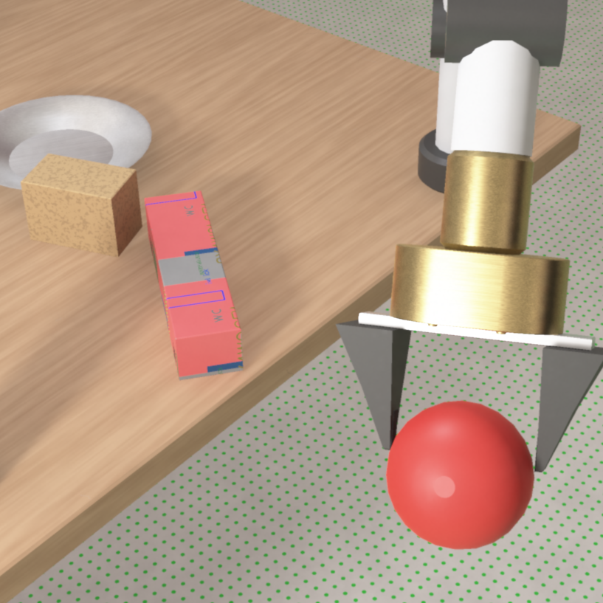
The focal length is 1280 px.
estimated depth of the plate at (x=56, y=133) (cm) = 119.8
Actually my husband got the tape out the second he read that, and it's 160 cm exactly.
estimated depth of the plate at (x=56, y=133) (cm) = 160
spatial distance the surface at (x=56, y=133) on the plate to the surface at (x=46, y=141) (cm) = 2.2
